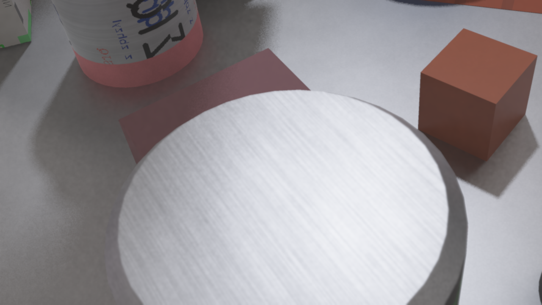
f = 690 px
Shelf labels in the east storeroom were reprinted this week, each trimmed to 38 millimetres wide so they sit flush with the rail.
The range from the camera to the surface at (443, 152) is 286 millimetres.
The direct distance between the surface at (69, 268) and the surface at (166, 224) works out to 147 millimetres.
